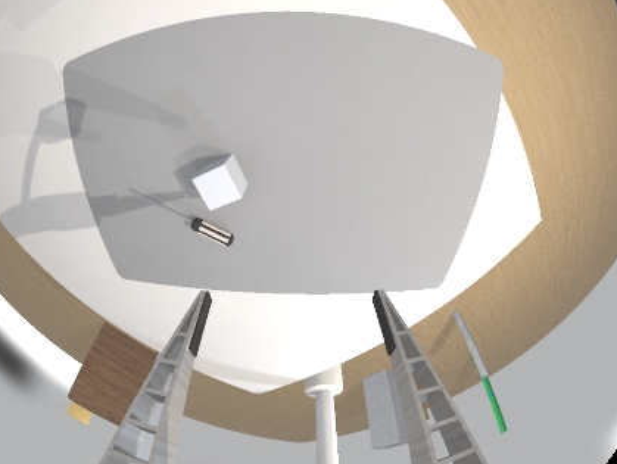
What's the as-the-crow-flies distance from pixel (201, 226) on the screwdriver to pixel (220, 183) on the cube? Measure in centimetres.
6.8

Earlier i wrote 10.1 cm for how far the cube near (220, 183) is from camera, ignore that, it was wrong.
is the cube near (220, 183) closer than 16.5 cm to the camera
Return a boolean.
False

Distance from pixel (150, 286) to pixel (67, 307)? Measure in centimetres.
237

